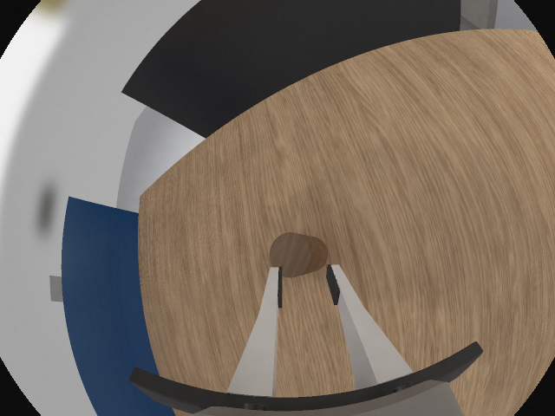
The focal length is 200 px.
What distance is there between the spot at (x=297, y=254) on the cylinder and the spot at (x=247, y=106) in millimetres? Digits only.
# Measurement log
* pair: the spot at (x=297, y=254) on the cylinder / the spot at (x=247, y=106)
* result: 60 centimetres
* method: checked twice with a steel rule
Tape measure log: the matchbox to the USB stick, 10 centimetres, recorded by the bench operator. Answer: 600
